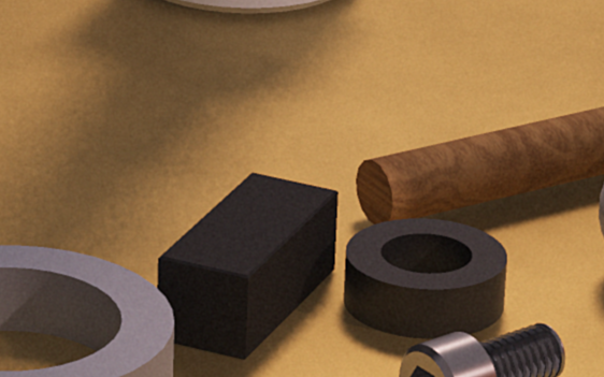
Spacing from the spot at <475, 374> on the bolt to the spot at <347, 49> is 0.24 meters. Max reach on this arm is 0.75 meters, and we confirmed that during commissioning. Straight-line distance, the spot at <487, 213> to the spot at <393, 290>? 0.08 meters
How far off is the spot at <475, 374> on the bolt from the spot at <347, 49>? 0.24 meters
